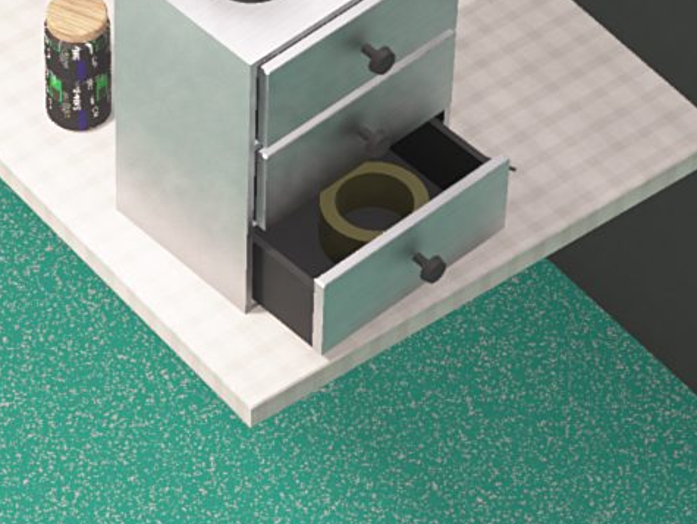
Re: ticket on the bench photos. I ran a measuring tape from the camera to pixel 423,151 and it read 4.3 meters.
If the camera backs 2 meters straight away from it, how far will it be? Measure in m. 6.3
